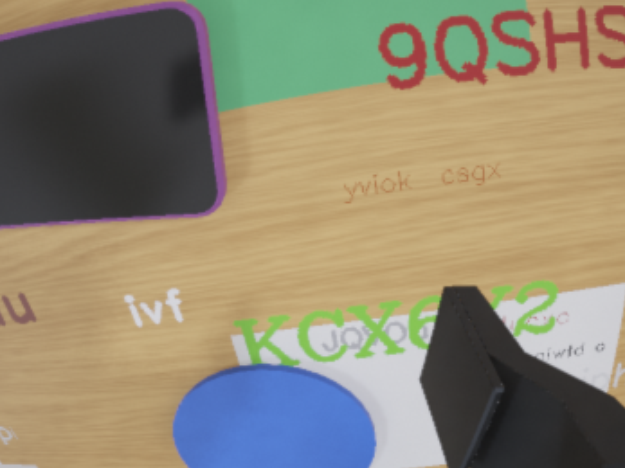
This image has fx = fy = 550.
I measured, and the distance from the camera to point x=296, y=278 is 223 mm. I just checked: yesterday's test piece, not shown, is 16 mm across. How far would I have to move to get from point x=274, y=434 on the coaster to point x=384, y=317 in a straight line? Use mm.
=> 85 mm.
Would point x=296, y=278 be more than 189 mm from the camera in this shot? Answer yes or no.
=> Yes.
